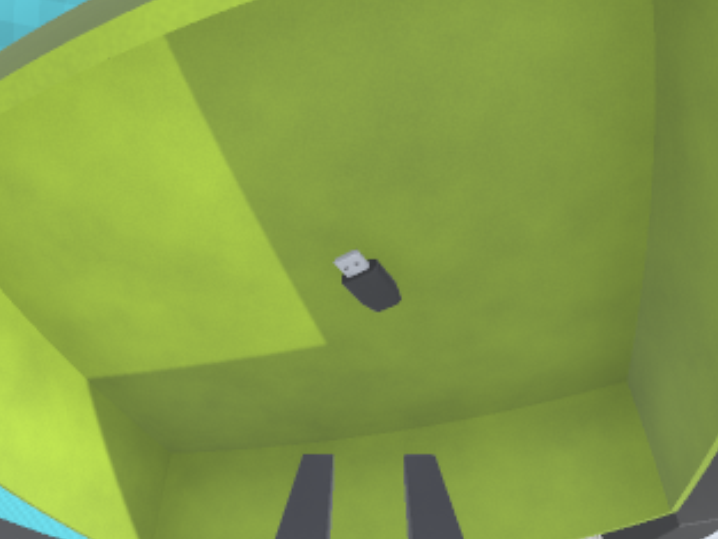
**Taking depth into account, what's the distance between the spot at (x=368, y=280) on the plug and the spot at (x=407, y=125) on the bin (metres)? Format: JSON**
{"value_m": 0.049}

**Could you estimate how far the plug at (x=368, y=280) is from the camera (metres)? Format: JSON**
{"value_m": 0.153}

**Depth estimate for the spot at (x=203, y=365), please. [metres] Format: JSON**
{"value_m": 0.197}

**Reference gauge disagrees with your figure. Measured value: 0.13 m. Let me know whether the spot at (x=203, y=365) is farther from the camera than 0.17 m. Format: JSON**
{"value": false}

